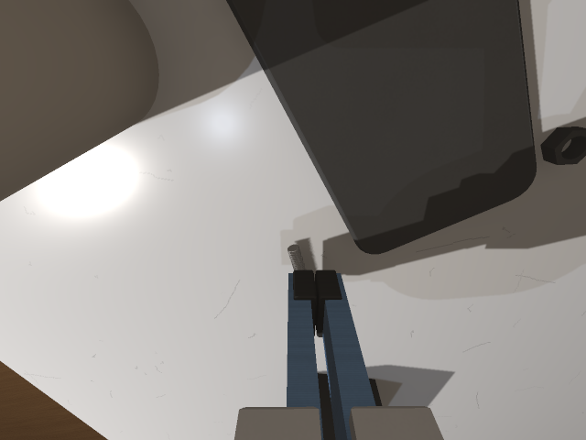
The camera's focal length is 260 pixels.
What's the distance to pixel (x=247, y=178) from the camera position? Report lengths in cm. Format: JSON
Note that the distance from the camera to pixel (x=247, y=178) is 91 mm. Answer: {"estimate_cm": 9.1}
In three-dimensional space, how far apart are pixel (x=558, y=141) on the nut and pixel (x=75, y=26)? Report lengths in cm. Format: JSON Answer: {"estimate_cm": 12.2}
